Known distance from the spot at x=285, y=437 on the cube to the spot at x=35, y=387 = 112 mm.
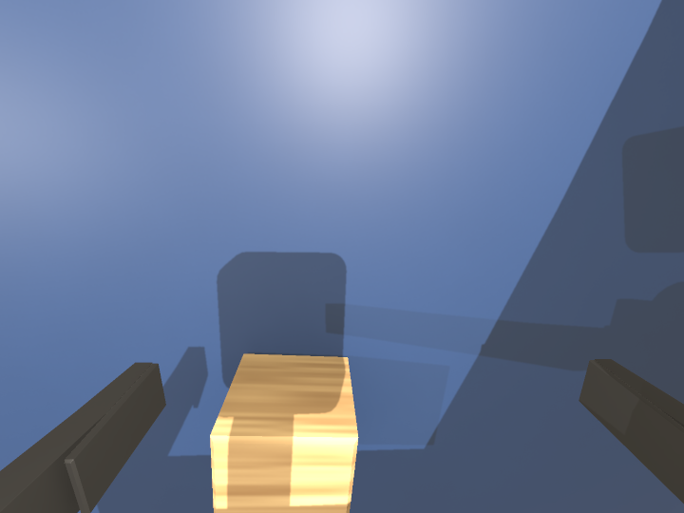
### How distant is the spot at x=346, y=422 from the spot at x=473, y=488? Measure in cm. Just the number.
10.9

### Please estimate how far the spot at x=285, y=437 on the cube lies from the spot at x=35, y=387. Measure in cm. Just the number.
11.2

